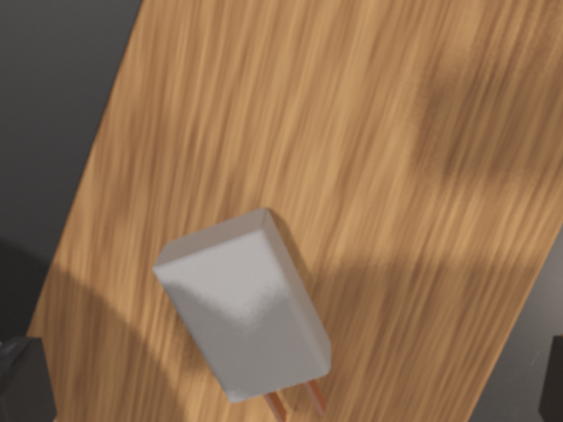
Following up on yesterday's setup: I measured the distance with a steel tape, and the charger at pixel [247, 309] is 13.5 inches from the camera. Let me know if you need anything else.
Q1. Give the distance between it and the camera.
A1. 13.5 inches

